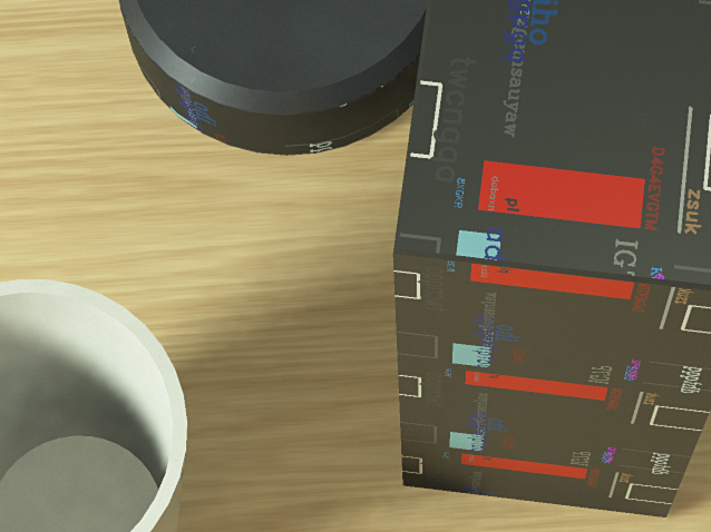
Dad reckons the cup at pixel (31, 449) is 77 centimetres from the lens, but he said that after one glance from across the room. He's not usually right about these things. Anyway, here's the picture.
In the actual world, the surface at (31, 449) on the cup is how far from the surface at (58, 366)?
roughly 4.3 centimetres
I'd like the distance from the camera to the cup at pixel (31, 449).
roughly 57.3 centimetres
